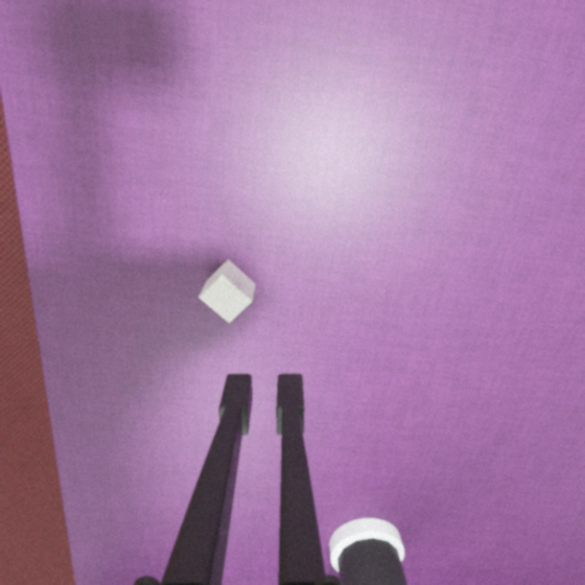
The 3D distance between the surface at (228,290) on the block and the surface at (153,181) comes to 107 millimetres.
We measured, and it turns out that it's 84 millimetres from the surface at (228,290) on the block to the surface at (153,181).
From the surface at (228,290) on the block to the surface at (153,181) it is 84 millimetres.
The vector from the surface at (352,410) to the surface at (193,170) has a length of 220 millimetres.
